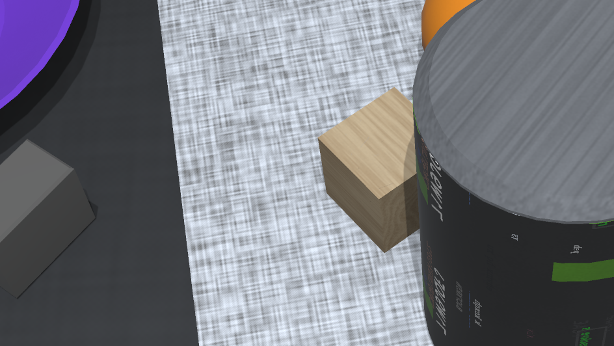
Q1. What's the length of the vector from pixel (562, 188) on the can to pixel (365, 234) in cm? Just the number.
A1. 13.5

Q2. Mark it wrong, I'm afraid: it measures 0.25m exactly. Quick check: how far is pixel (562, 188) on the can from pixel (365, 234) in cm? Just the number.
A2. 25

